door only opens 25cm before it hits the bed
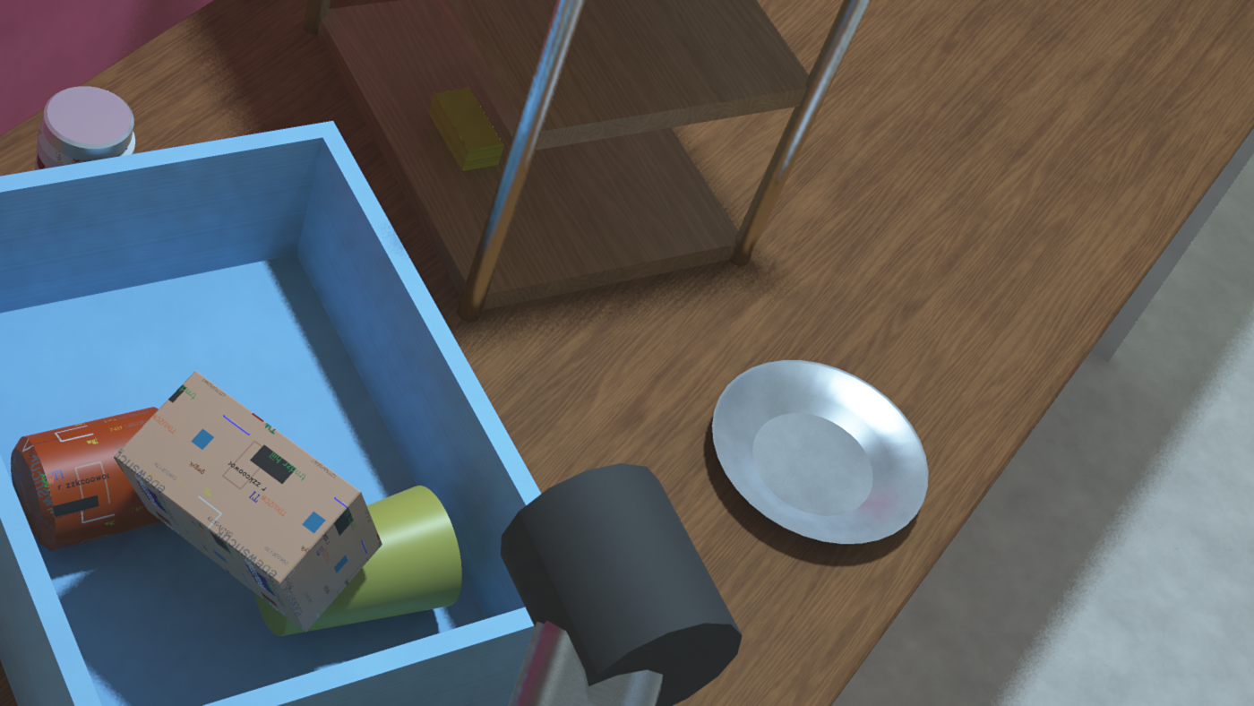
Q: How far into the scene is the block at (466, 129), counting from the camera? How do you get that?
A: True span ≈ 3.6 cm
Endpoints: (445, 141), (486, 116)
Span in pixels = √((486 − 445)² + (141 − 116)²) = 48 px
Focal length ≈ 2080 px
Distance = focal length × true span / span in pixels = 2080 × 3.6 / 48 = 156.0 cm
